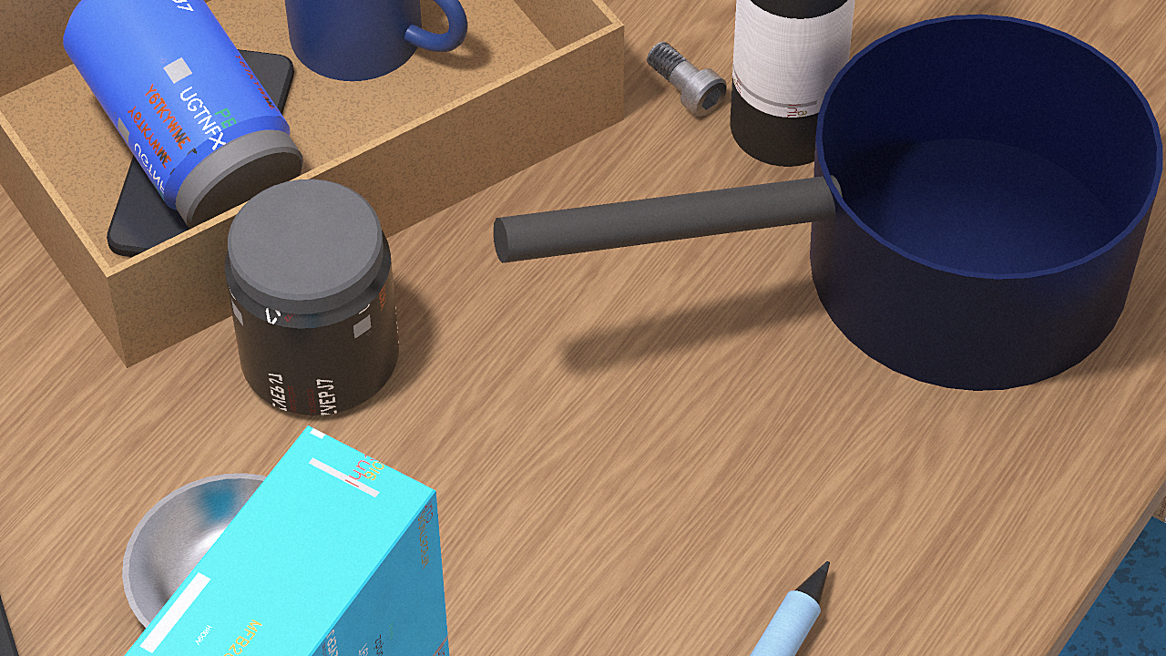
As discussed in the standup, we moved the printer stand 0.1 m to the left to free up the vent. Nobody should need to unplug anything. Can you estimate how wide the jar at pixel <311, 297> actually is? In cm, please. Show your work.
Distance from the camera ≈ 140.5 cm
Edges: (231, 310), (393, 283)
Span in the image = sqrt((393 - 231)^2 + (310 - 283)^2) = 164 px
Focal length ≈ 2920 px
Real span = distance from the camera * span in the image / focal length = 140.5 * 164 / 2920 = 7.9 cm
